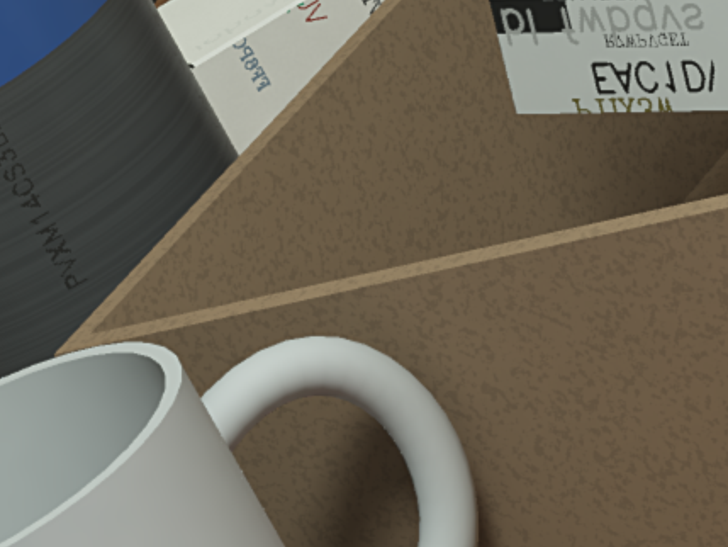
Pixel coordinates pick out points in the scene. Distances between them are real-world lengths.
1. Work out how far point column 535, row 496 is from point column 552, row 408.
Roughly 2 centimeters.
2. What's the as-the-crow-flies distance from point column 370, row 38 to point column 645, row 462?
Roughly 15 centimeters.
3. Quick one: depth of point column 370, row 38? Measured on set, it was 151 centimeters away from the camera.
151 centimeters.
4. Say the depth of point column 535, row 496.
Roughly 140 centimeters.
